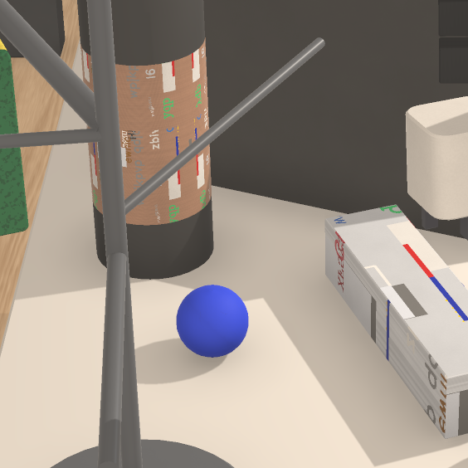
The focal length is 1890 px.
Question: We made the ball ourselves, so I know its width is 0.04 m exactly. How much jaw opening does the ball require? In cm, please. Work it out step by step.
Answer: True size ≈ 4.0 cm (from the question)
So the width is 4.0 cm.
